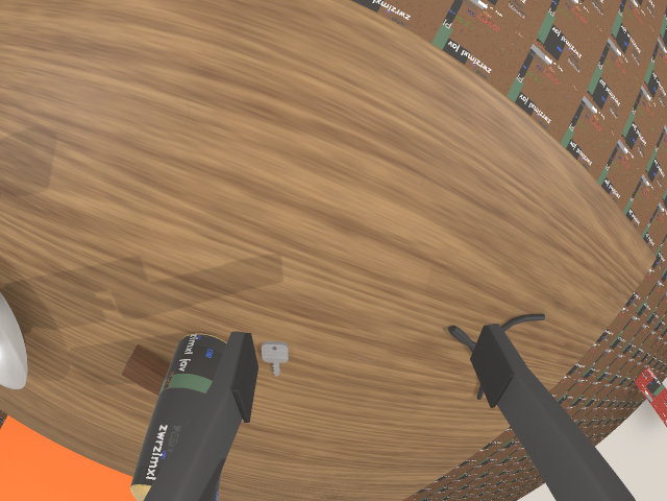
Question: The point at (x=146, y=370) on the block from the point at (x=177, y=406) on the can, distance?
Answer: From the point at (x=146, y=370) on the block to the point at (x=177, y=406) on the can it is 83 millimetres.

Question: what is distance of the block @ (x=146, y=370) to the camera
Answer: The scene depth at the block @ (x=146, y=370) is 228 millimetres.

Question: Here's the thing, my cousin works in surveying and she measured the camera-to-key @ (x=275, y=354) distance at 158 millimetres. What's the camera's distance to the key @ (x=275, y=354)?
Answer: The z-distance from the camera to the key @ (x=275, y=354) is 158 millimetres.

